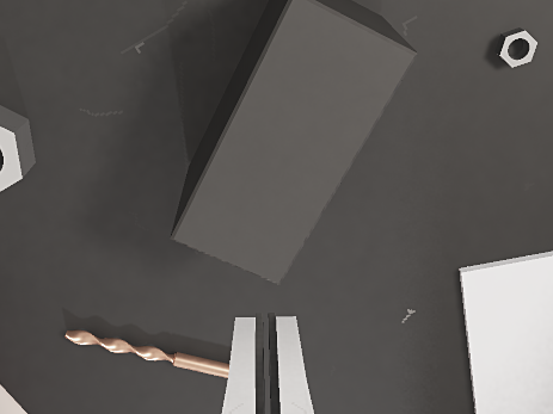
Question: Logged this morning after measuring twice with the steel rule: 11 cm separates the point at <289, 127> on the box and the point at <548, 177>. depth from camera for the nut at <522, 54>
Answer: 20.1 cm.

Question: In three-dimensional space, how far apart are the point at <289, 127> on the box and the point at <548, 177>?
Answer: 11 cm.

